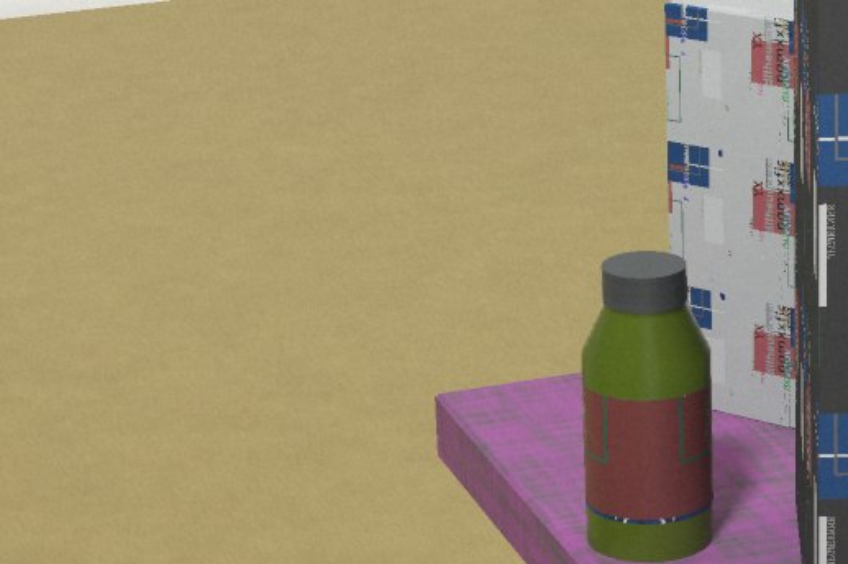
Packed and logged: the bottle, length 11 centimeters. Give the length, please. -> 11 centimeters.
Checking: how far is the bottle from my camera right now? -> Roughly 109.7 centimeters.
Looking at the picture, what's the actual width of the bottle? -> Roughly 4.5 centimeters.
